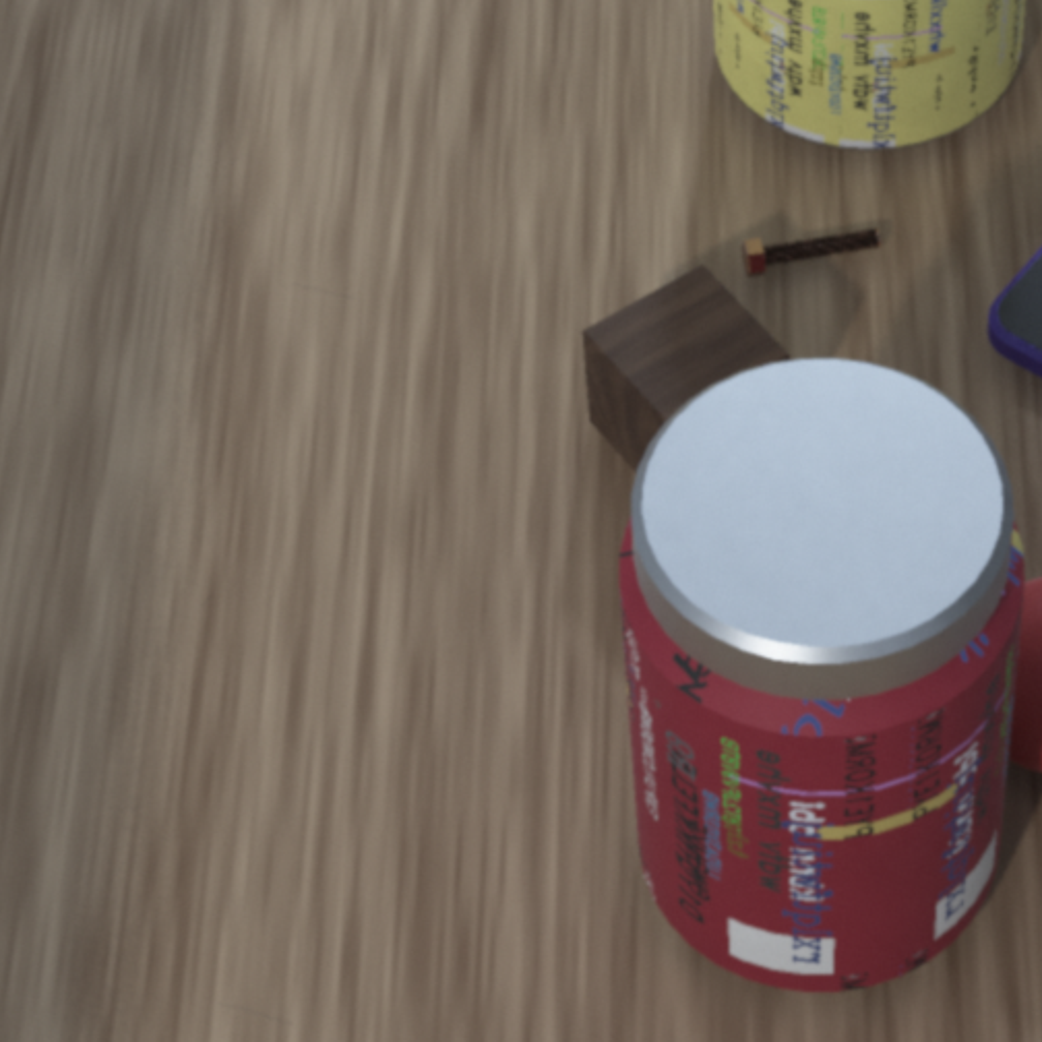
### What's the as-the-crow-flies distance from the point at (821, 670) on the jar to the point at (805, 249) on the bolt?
21.7 cm

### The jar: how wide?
6.9 cm

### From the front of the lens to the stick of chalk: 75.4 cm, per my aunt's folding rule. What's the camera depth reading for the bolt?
75.7 cm

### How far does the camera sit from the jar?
55.8 cm

